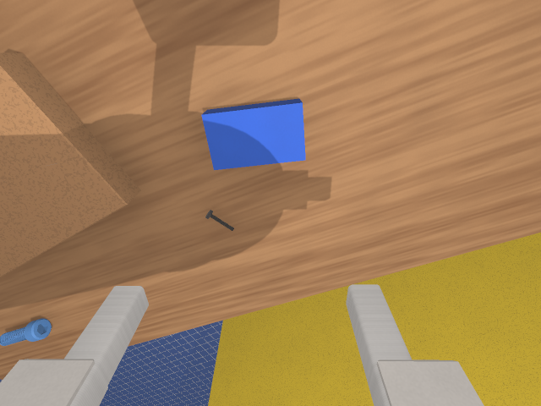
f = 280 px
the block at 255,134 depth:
16 cm
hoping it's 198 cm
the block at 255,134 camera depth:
16 cm
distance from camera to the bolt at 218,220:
21 cm
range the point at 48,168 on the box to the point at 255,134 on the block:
13 cm
